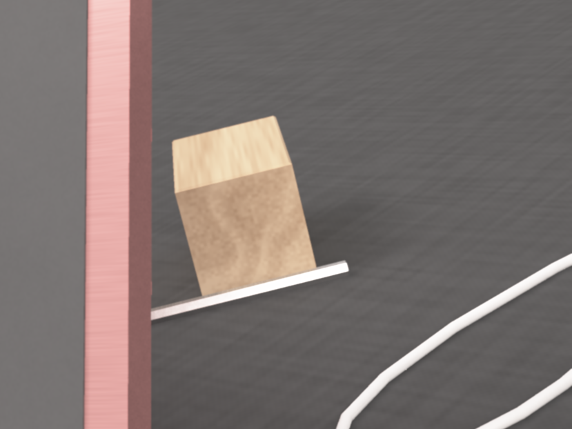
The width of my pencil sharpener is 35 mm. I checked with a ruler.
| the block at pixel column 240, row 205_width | 39 mm |
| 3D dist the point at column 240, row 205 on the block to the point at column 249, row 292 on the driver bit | 29 mm |
